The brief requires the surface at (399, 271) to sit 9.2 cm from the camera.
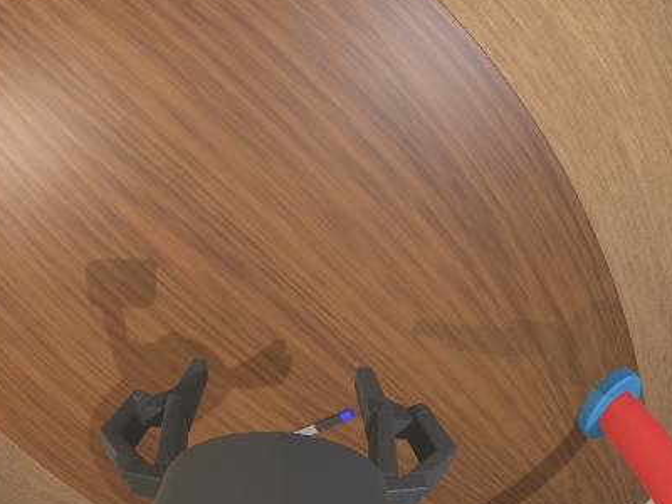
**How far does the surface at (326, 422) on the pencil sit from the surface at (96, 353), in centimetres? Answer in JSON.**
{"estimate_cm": 20}

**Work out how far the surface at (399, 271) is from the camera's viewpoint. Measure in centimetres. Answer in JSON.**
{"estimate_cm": 24.9}

